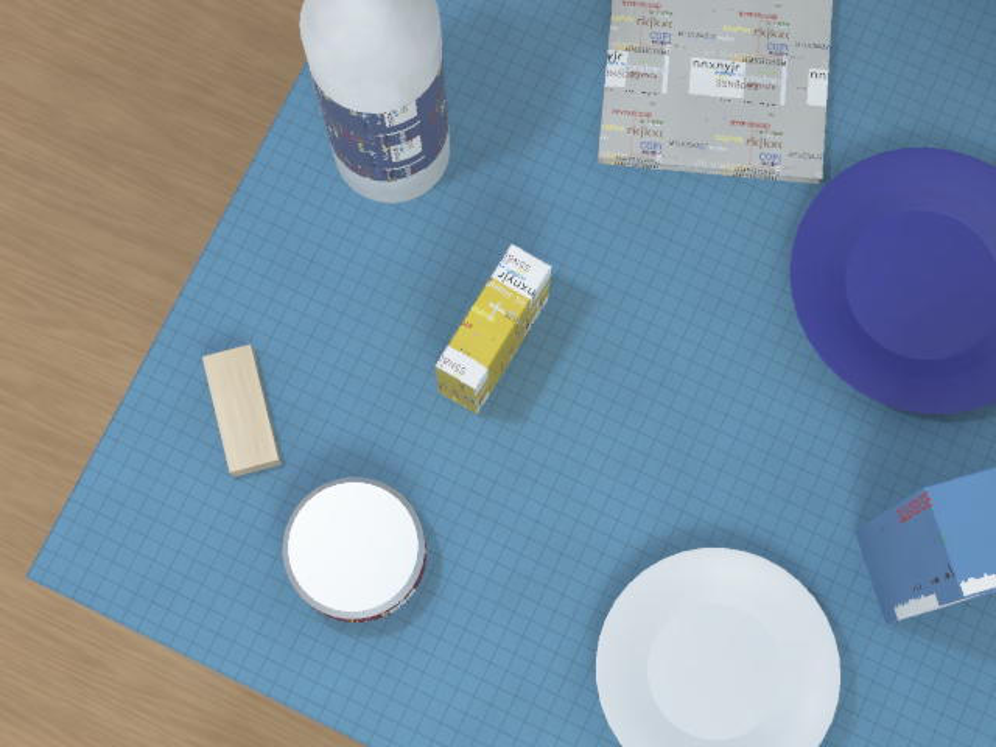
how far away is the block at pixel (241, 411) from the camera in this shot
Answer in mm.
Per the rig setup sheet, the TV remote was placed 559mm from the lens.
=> 999
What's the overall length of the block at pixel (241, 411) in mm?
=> 79
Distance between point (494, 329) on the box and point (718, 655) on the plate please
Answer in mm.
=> 240
